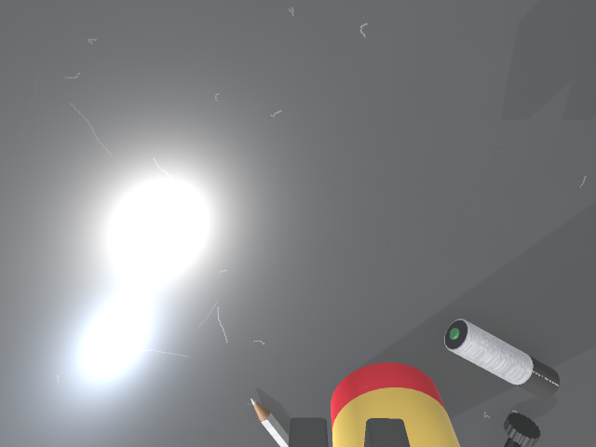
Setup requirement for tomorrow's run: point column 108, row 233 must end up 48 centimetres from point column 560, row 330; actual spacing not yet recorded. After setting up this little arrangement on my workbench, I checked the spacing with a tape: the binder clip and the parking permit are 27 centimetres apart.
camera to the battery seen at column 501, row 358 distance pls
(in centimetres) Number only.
16.9
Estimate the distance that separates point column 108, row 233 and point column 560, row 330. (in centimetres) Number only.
19.5
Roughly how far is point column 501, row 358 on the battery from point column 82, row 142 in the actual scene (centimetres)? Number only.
18.4
